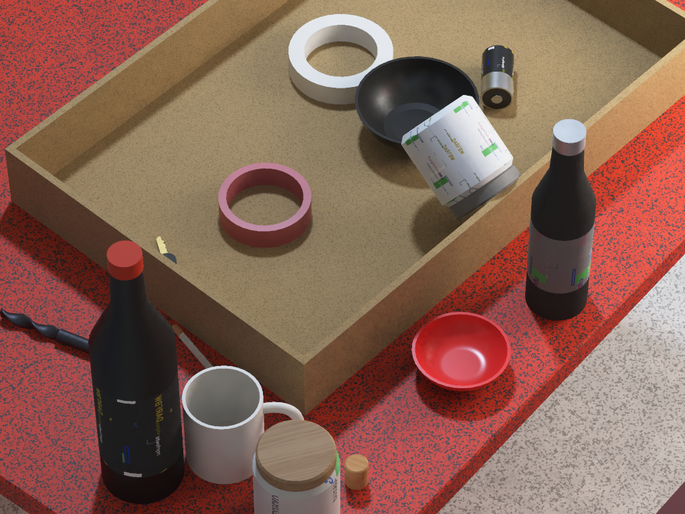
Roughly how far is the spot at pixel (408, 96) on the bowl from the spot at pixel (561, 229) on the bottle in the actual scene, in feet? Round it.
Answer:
Looks like 1 ft.
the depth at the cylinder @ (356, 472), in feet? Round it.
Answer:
Looks like 9 ft.
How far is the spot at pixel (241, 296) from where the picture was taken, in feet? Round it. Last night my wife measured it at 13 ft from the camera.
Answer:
No need to estimate: it's 13 ft.
